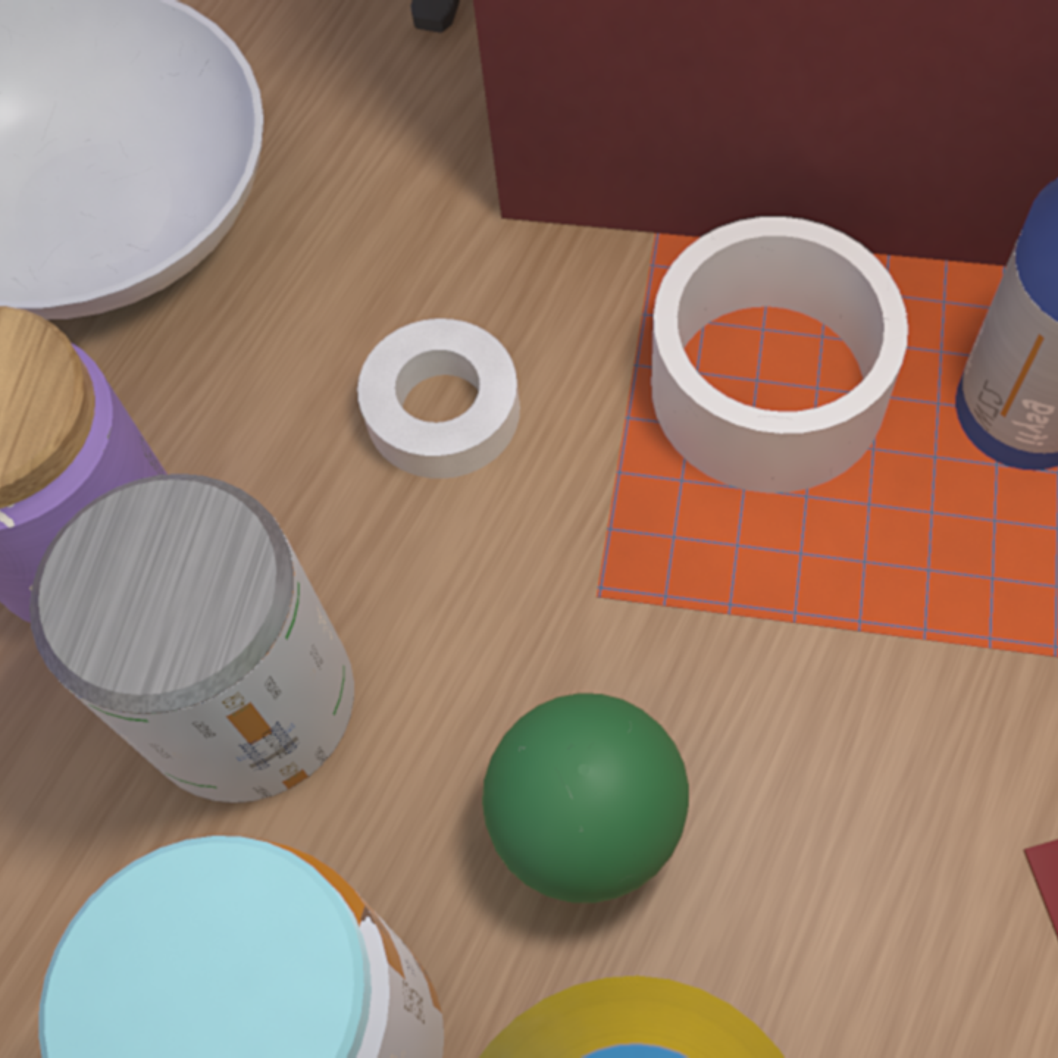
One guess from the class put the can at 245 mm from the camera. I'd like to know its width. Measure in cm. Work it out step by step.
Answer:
Depth ~ 40.9 cm
Opposite edges: (111, 727), (290, 548)
Span in pixels = sqrt((290 - 111)**2 + (727 - 548)**2) = 253 px
Focal length ~ 1440 px
True span = depth * span in pixels / focal length = 40.9 * 253 / 1440 = 7.2 cm
